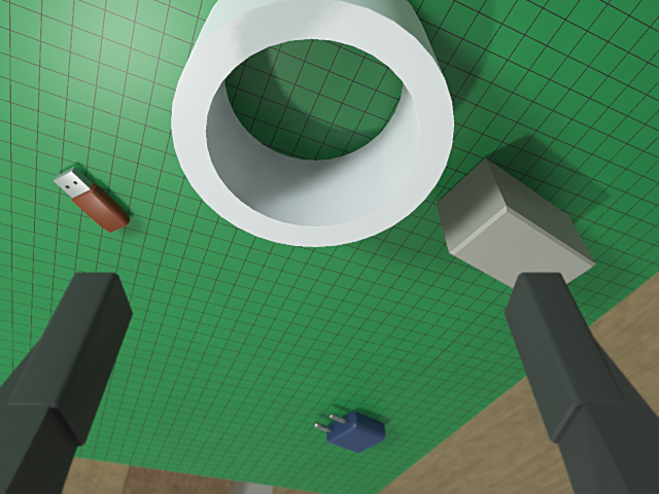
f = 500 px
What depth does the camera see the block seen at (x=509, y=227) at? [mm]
219 millimeters.
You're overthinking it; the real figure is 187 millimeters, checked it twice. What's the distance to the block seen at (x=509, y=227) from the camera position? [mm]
187 millimeters, as you mentioned.
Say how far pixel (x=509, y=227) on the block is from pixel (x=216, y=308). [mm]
Straight line: 157 millimeters.
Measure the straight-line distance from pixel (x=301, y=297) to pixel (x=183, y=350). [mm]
85 millimeters
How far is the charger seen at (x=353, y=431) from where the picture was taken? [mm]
Depth: 340 millimeters.
